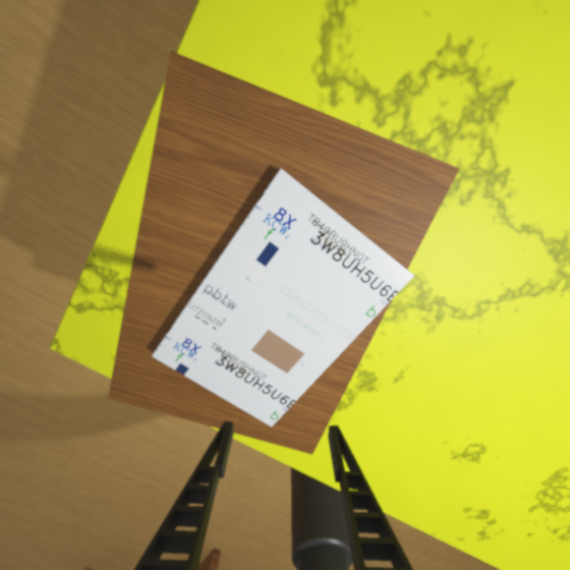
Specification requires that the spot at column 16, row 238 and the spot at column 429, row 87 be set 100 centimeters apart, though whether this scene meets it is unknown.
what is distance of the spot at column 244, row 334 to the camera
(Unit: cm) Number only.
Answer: 29.3
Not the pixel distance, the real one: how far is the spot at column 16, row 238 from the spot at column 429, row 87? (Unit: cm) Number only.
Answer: 125.6
